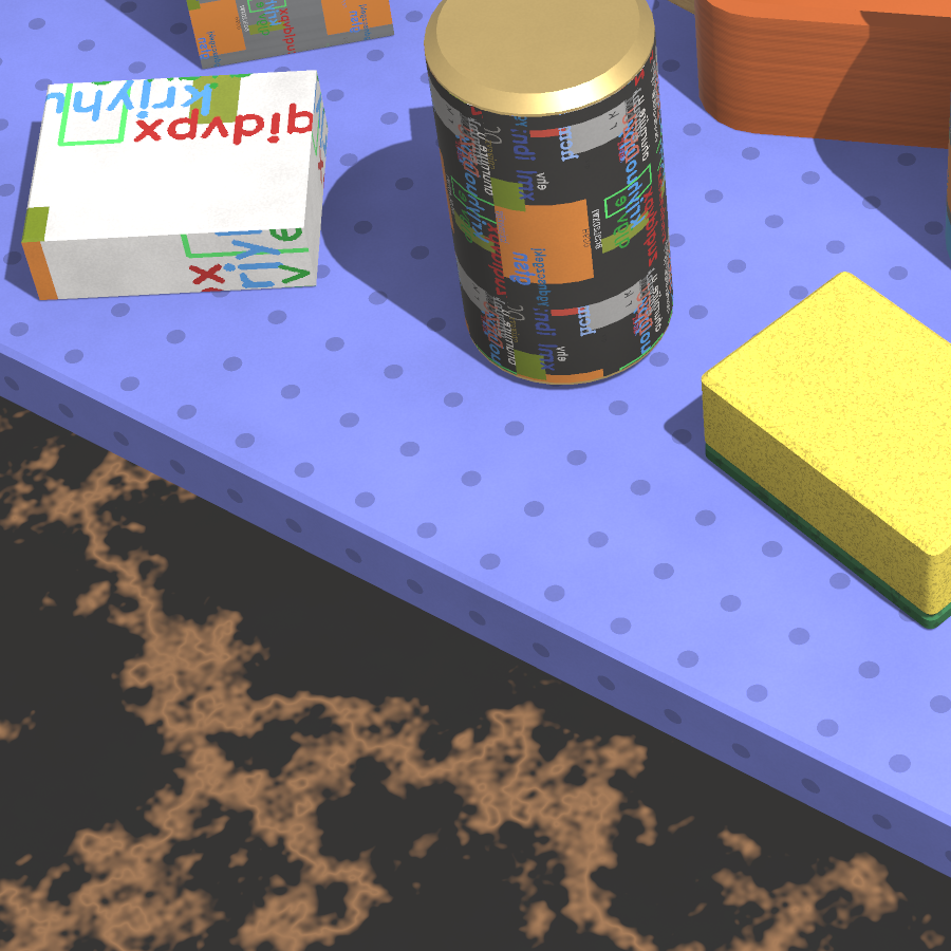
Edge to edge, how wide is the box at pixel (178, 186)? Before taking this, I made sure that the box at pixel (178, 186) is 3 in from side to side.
3 in, as you mentioned.

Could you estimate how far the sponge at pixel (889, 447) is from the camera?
It's 25.3 in away.

